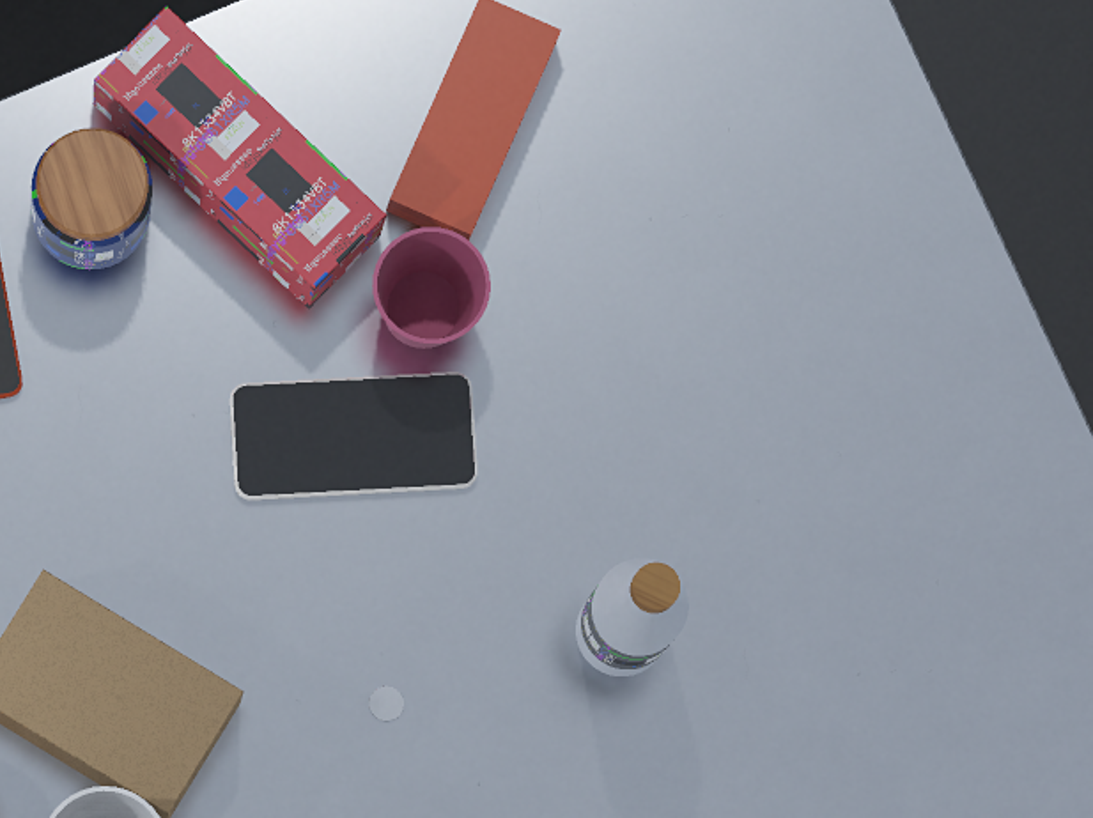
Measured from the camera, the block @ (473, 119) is 4.04 m away.
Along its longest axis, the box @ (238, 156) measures 0.2 m.
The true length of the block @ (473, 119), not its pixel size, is 0.16 m.
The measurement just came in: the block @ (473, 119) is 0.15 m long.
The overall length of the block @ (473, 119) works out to 0.15 m.
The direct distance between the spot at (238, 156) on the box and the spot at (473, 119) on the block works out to 0.16 m.
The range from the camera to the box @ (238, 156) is 3.83 m.
